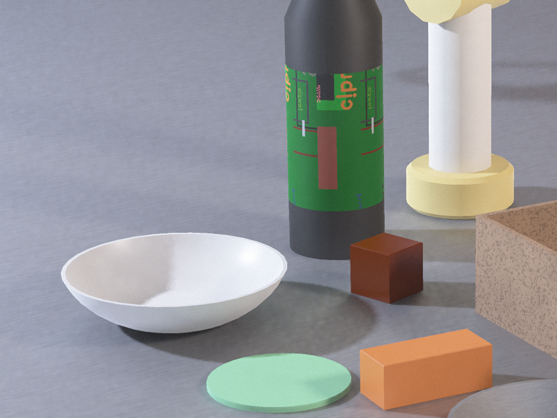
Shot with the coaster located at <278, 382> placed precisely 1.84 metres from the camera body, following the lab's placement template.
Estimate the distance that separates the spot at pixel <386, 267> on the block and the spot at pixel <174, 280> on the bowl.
Around 0.19 metres.
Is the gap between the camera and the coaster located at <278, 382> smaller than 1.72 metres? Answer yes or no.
No.
